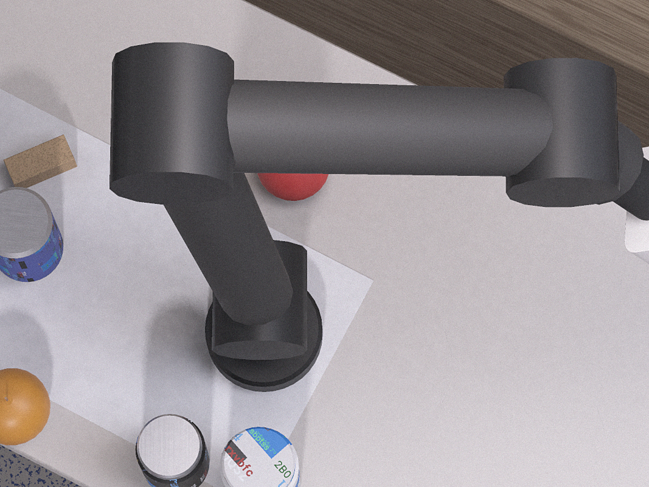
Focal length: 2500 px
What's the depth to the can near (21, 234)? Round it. Its depth is about 2.5 m.
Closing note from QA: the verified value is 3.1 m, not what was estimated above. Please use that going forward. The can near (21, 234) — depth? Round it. It's 3.1 m away.
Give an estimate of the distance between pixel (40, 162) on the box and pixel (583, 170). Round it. It comes to 1 m.
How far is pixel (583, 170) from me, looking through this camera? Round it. Depth: 2.4 m.
